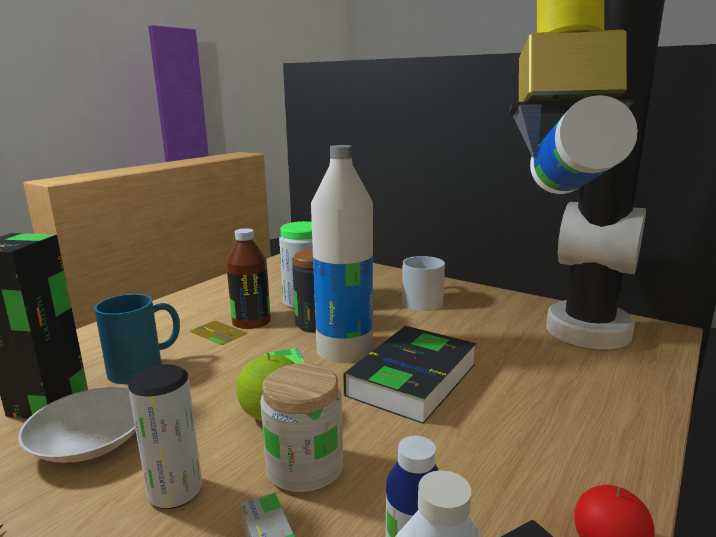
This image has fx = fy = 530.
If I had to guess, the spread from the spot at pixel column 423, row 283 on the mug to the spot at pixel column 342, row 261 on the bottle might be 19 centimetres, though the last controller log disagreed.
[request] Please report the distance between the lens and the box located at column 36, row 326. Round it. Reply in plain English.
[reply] Looks like 62 centimetres.
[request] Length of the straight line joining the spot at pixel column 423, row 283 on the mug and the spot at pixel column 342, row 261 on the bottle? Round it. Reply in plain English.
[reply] 26 centimetres or so.
